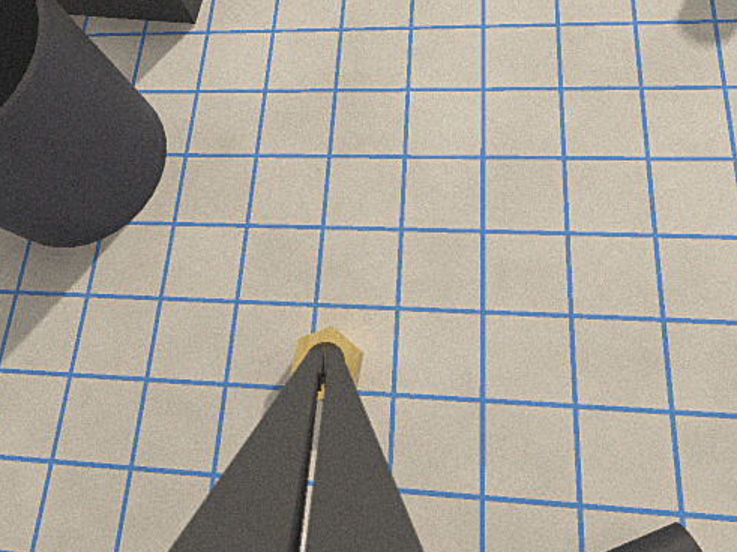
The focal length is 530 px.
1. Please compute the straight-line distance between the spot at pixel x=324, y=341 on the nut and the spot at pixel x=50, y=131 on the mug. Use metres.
Approx. 0.127 m
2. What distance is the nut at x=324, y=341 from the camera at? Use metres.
Approx. 0.215 m
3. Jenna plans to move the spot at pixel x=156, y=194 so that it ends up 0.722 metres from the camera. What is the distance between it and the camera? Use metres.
Approx. 0.255 m
